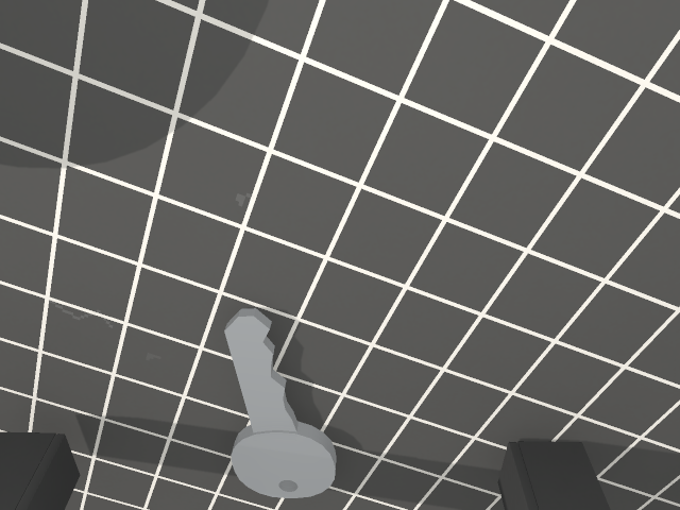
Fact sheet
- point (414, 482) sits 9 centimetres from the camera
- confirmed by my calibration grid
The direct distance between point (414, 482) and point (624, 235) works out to 5 centimetres.
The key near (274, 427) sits 8 centimetres from the camera.
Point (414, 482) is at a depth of 9 centimetres.
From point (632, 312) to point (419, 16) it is 4 centimetres.
